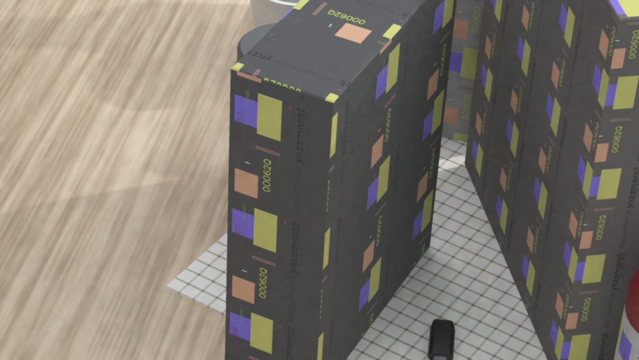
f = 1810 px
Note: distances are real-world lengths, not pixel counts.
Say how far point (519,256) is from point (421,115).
about 12.5 cm

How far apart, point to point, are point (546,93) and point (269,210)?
about 18.2 cm

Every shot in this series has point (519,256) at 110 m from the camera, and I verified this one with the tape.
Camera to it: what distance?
I think there's been a mix-up: it looks like 111.9 cm, not 110 m.

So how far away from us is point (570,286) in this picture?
about 102.4 cm

